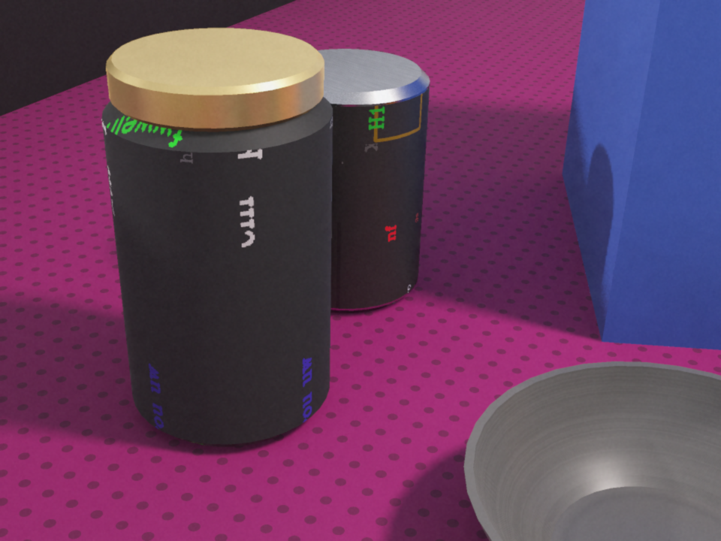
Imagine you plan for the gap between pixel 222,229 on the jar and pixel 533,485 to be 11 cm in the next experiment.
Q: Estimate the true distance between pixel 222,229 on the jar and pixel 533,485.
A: 14.1 cm
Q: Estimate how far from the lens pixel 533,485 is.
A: 34 cm
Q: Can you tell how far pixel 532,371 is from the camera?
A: 42.4 cm
